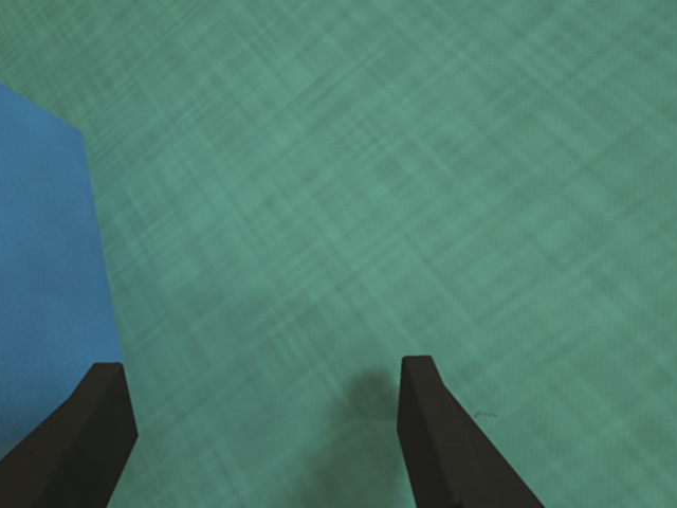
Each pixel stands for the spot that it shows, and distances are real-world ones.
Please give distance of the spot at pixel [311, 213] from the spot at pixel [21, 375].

0.079 meters

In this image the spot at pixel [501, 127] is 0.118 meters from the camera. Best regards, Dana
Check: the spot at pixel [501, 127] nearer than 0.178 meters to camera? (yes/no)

Yes

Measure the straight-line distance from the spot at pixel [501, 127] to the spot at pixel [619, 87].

0.028 meters

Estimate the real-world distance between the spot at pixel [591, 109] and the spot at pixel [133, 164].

0.136 meters

